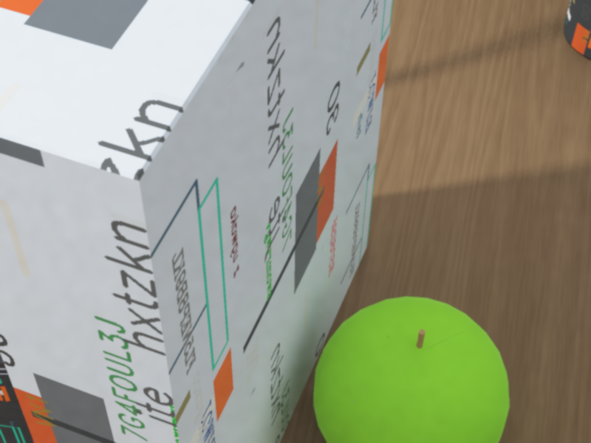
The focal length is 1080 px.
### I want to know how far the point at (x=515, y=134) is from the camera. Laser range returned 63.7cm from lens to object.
63.7cm.

